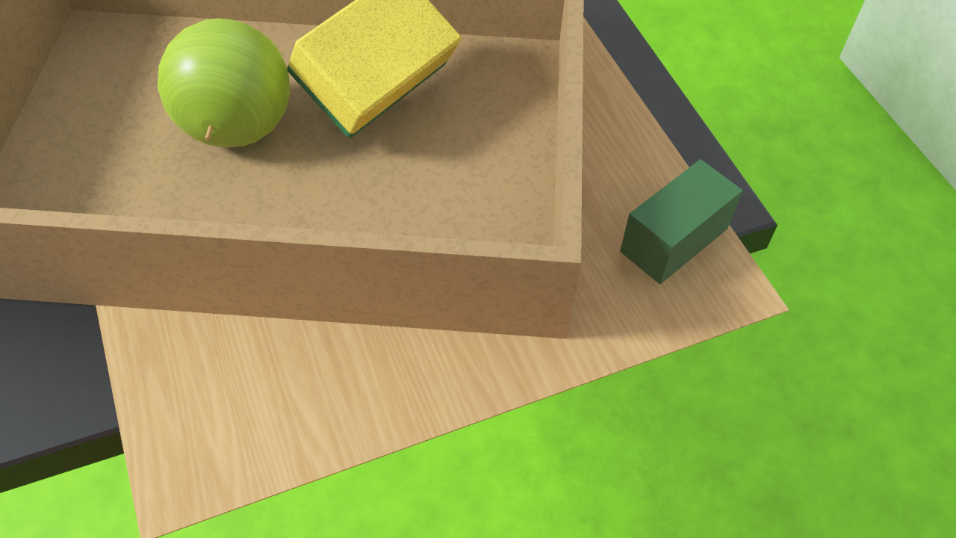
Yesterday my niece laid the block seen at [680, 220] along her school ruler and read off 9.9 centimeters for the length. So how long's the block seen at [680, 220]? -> 9.9 centimeters end to end.
